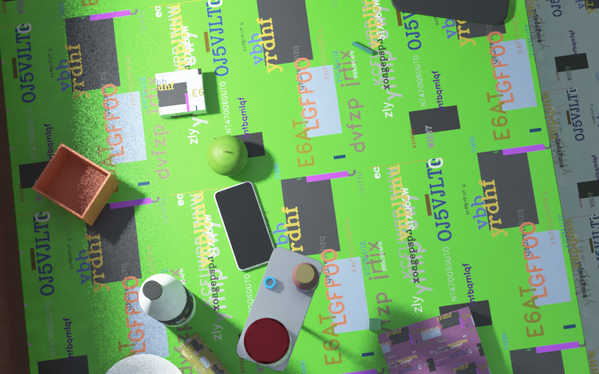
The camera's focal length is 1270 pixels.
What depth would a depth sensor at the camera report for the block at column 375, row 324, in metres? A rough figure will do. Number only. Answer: 2.3
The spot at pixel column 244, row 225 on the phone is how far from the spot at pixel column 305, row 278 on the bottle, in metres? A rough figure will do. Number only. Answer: 0.3
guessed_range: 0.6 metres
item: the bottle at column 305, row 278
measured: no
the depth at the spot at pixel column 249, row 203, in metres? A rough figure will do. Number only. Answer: 2.3
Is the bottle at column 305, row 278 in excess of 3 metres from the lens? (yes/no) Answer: no
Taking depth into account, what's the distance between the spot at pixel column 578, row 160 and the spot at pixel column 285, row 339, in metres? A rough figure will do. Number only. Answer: 1.5
